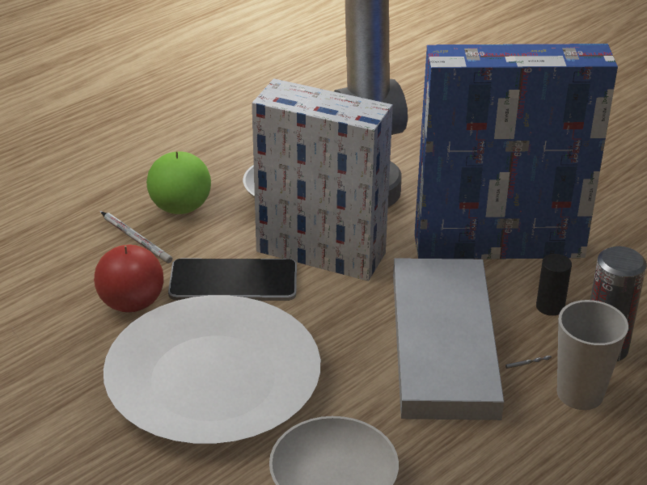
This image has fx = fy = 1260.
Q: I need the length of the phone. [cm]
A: It comes to about 15cm.
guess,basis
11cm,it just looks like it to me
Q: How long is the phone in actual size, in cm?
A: Probably 15cm.
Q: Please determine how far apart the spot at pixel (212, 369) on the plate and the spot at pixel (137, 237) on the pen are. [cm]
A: My estimate is 26cm.
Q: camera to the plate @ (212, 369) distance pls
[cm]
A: It's about 142cm away.
